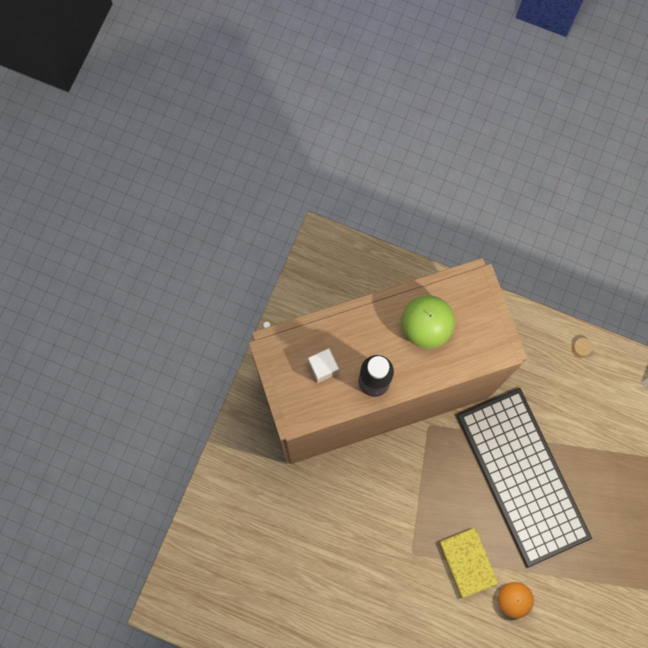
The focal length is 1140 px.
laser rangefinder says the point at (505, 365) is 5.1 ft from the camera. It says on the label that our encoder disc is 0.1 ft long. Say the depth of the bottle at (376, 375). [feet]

4.7

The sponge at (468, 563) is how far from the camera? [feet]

5.9

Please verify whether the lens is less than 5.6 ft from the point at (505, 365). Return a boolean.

True

